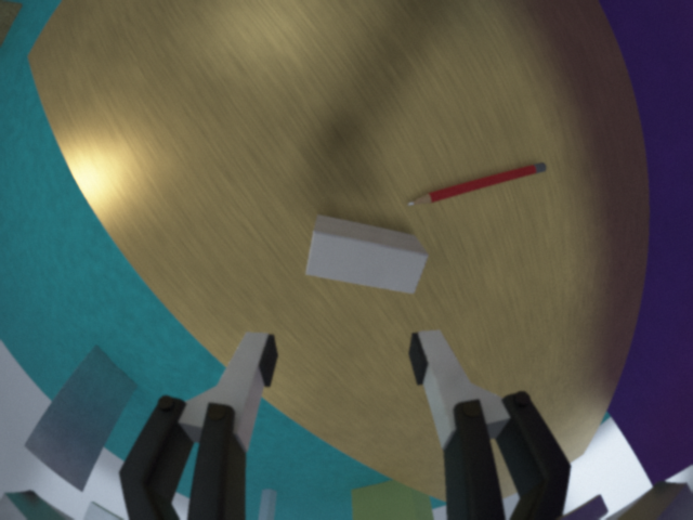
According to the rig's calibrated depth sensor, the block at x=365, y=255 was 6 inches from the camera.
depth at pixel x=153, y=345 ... 44 inches.
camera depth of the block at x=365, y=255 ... 6 inches.
